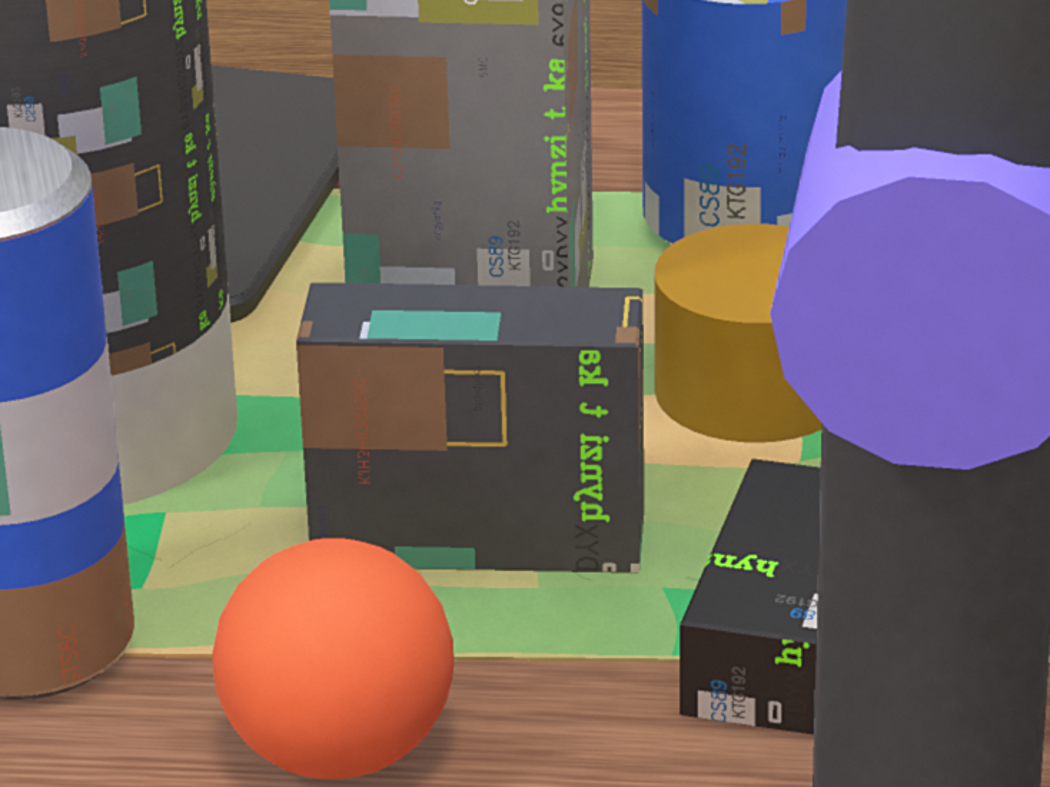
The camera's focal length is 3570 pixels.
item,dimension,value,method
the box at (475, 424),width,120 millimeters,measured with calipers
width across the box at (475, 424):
120 millimeters
